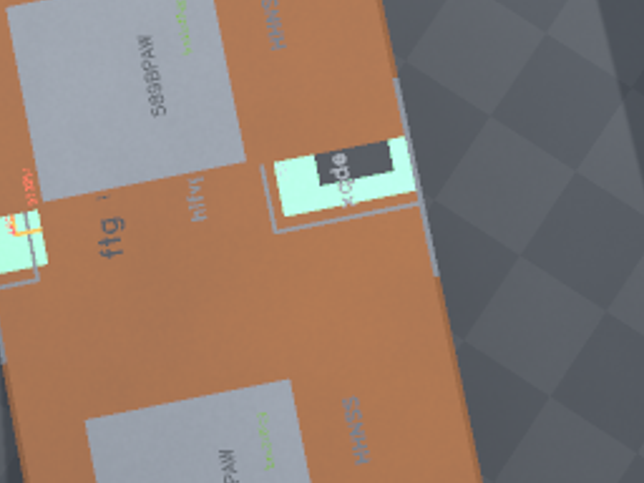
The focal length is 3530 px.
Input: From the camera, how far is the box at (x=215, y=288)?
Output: 485 millimetres.
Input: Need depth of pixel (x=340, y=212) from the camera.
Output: 486 millimetres.
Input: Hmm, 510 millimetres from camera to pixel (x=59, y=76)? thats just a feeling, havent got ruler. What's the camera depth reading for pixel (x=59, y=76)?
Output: 490 millimetres.
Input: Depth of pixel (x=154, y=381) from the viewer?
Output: 483 millimetres.
